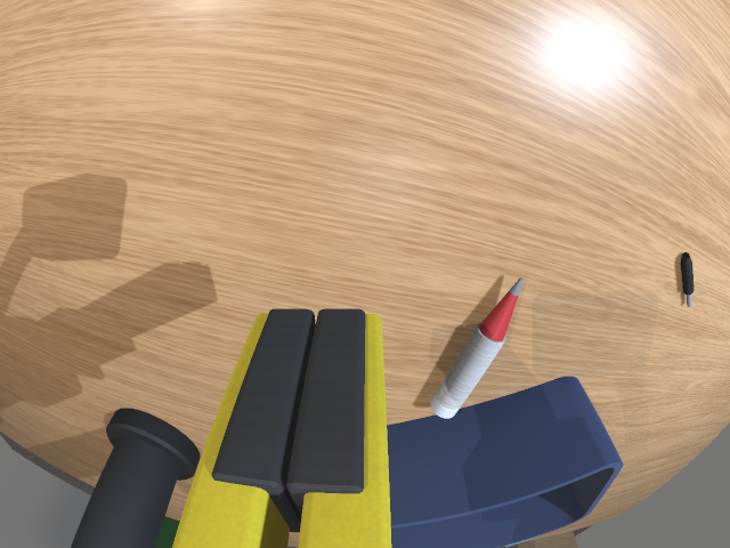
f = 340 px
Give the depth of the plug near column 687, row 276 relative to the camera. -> 15.2cm
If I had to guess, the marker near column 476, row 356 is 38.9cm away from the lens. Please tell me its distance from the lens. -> 16.5cm
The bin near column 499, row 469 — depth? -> 16.4cm
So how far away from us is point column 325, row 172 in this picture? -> 13.4cm
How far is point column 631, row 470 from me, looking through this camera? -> 32.6cm
